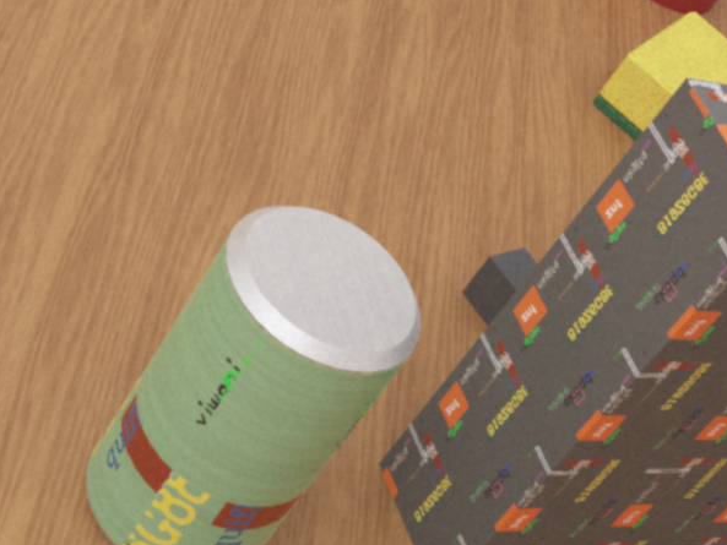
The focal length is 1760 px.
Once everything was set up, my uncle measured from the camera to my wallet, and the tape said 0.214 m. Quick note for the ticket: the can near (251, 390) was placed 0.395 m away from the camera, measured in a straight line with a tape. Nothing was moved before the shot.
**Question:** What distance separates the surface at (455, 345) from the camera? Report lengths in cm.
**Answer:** 56

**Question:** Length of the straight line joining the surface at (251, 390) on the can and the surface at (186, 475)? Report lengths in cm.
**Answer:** 3.4

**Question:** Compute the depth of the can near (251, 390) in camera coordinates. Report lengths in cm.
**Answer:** 39.5

